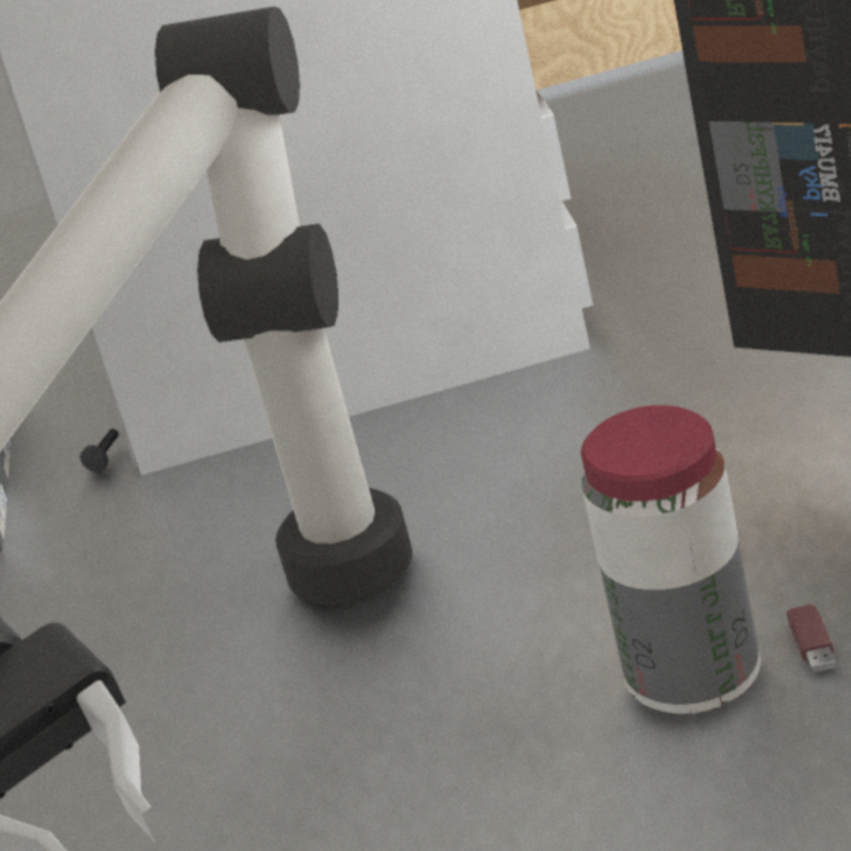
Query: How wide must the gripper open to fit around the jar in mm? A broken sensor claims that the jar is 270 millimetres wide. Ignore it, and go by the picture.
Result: 68 millimetres
